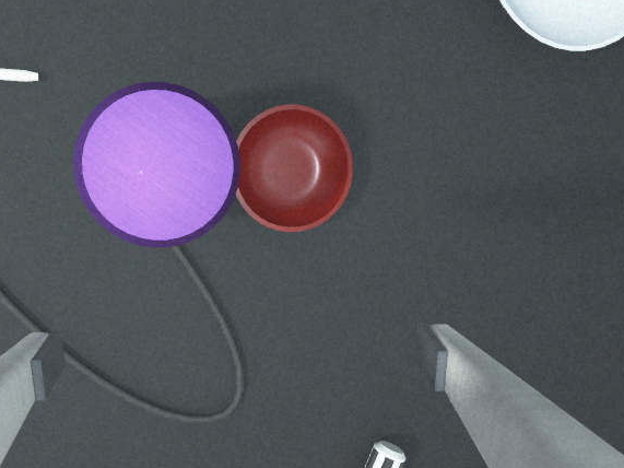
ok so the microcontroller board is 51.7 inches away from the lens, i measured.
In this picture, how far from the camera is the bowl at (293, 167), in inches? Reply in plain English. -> Close to 14.9 inches.
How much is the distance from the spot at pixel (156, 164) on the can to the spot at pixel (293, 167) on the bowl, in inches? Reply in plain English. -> Roughly 5.5 inches.
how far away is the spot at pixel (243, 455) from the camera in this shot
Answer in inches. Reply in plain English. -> Somewhere near 15.4 inches.
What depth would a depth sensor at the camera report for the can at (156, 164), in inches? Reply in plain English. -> That's 9.9 inches.
